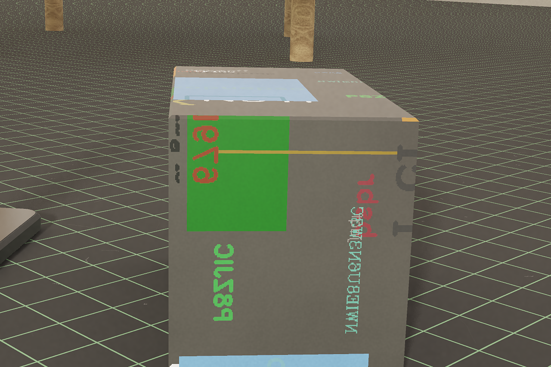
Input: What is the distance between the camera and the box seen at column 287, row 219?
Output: 237 mm.
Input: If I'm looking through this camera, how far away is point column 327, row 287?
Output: 243 mm.
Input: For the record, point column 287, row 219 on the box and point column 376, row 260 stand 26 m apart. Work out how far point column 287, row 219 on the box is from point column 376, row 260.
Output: About 26 mm, going by the photo. Is 26 m a typo?
